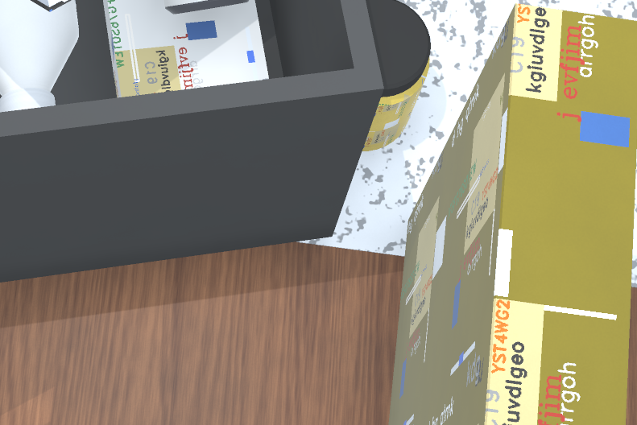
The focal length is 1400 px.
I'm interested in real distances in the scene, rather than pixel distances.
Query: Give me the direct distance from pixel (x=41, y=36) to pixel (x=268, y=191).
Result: 0.148 m
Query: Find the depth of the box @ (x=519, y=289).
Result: 0.564 m
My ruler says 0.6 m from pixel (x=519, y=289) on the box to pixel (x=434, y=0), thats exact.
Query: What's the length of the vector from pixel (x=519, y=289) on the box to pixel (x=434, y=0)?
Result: 0.6 m
